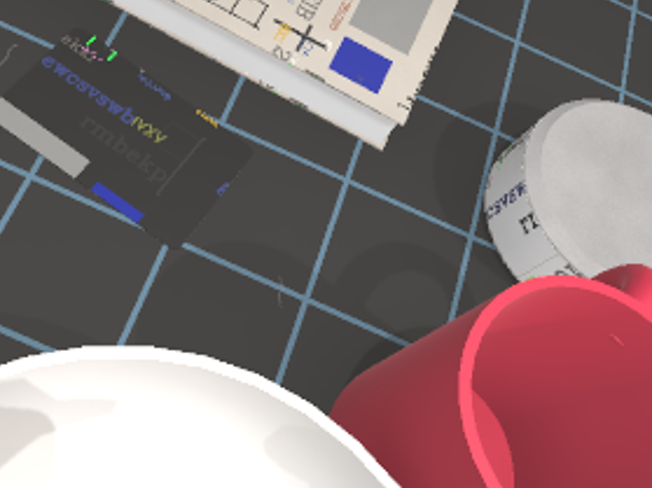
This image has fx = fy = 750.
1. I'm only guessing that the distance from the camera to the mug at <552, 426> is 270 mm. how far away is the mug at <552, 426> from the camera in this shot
251 mm
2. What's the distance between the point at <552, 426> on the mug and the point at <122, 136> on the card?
175 mm
